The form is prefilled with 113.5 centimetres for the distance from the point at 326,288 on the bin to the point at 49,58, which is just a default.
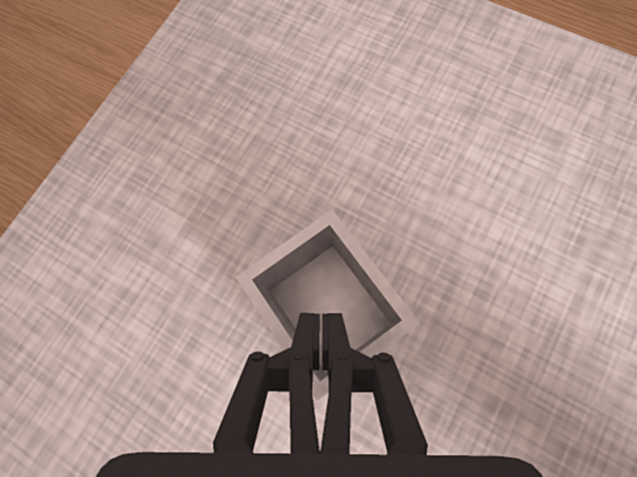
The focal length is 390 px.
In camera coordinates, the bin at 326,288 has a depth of 31.5 centimetres.
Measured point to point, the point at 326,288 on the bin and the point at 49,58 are 136.1 centimetres apart.
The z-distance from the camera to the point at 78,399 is 30.9 centimetres.
